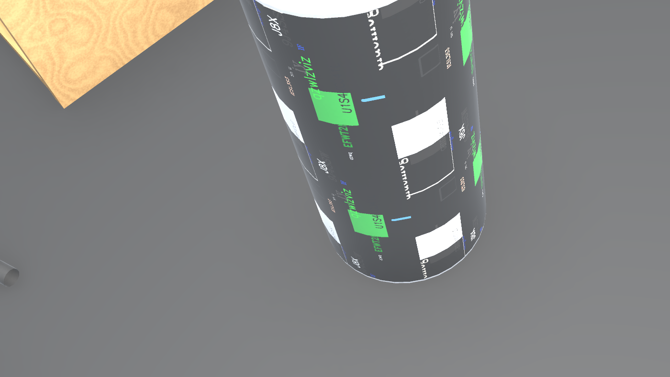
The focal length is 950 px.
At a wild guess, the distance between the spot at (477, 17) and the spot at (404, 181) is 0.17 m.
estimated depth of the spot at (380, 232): 0.271 m.
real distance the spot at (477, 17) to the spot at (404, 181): 0.129 m.
